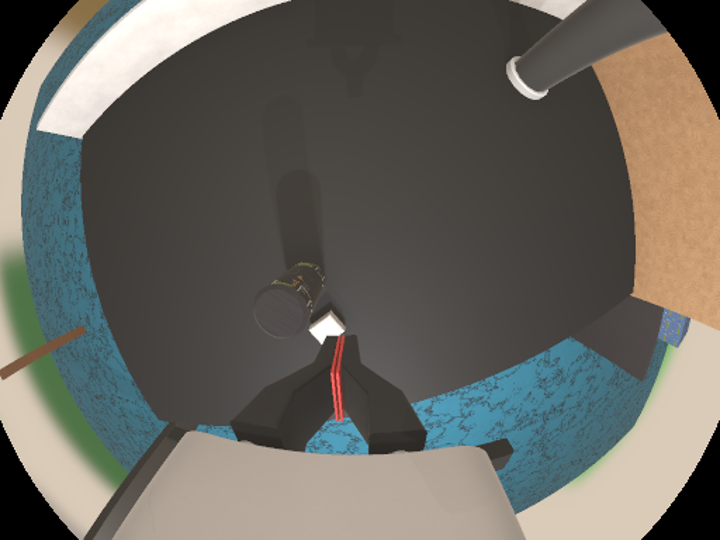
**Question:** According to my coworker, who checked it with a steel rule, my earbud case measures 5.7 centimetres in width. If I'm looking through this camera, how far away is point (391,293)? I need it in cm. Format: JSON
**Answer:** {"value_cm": 33.9}

